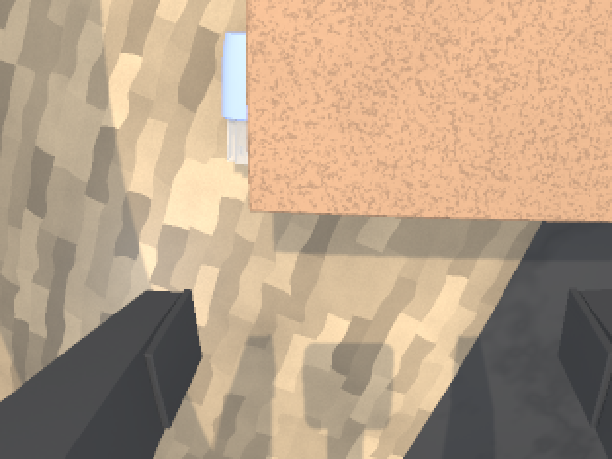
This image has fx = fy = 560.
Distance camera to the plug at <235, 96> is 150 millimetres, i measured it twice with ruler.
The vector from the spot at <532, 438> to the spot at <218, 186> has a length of 152 millimetres.
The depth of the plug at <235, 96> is 150 millimetres.
